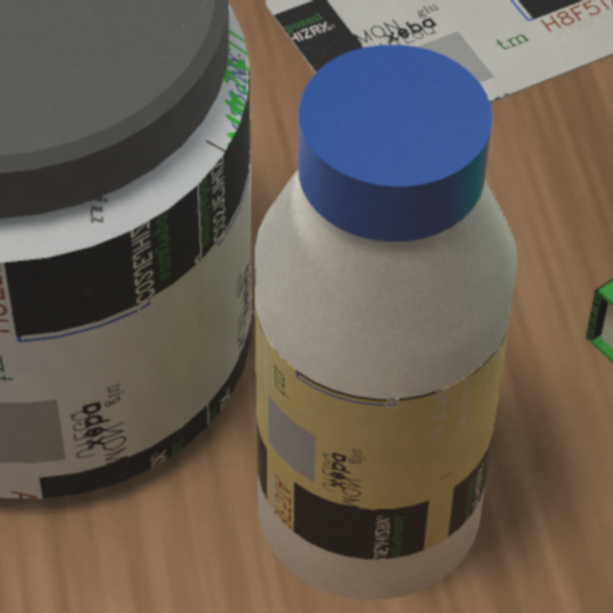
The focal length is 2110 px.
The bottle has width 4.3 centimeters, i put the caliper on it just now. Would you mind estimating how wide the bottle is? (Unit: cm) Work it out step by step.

Real size ≈ 4.3 cm (your figure)
There's nothing to calculate: the width is 4.3 cm.
